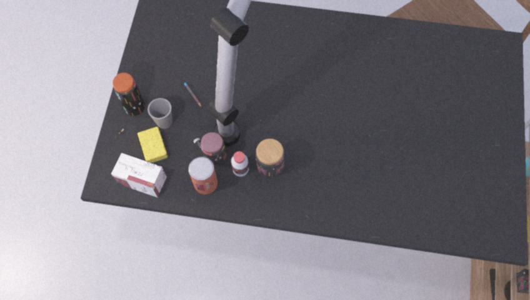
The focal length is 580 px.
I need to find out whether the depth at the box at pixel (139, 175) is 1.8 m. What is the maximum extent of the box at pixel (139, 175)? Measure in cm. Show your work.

Distance: about 158.9 cm
Endpoints: (115, 166), (163, 183)
Apparent size = sqrt((163 - 115)^2 + (183 - 166)^2) = 51 px
Actual size = distance * apparent size / focal length = 158.9 * 51 / 580 = 14.0 cm
